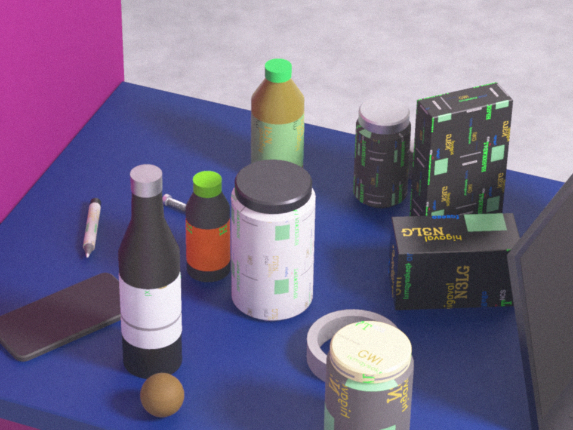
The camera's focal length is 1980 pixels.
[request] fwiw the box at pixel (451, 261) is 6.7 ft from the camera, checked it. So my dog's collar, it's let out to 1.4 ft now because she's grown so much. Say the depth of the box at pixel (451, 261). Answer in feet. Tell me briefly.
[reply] The box at pixel (451, 261) sits 6.7 ft from the camera.
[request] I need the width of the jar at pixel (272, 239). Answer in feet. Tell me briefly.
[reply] The jar at pixel (272, 239) has a width of 0.3 ft.
